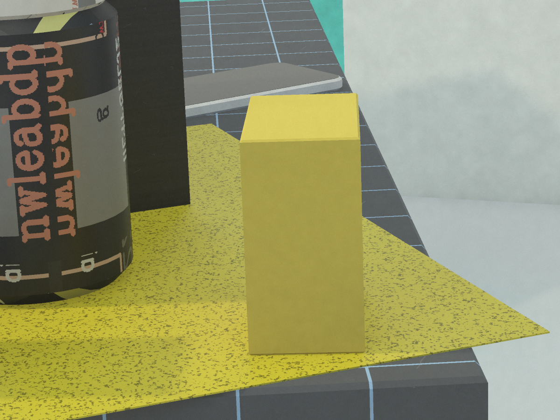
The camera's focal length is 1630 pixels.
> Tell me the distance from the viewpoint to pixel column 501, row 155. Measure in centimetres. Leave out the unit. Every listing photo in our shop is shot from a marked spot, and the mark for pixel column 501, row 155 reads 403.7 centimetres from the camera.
403.7
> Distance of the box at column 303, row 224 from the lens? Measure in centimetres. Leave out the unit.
60.1
